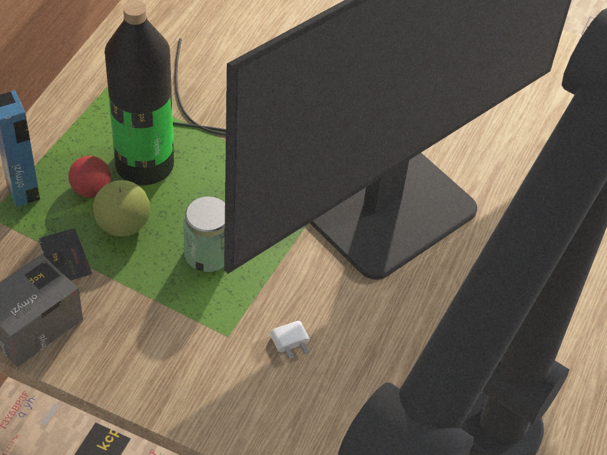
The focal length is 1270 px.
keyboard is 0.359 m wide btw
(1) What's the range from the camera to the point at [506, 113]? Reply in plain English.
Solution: I'd estimate 2.011 m.
